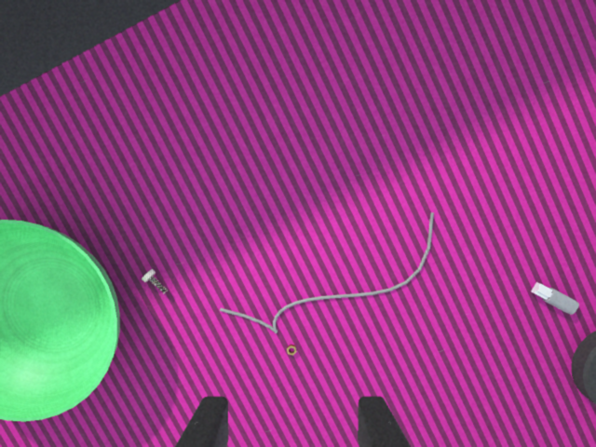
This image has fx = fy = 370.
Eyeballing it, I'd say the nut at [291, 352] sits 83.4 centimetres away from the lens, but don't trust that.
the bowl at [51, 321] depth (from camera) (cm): 39.9
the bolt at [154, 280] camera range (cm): 38.9
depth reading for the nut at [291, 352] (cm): 40.1
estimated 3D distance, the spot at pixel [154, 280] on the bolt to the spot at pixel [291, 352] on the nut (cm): 16.7
